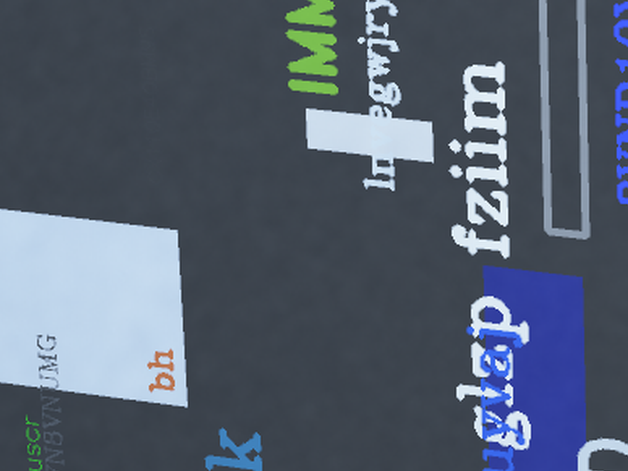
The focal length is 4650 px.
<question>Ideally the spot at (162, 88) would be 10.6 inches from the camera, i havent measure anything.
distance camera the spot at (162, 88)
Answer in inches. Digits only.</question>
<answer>12.9</answer>
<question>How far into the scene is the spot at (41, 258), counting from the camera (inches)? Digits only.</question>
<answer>13.2</answer>
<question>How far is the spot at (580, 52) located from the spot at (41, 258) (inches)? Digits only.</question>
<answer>1.8</answer>
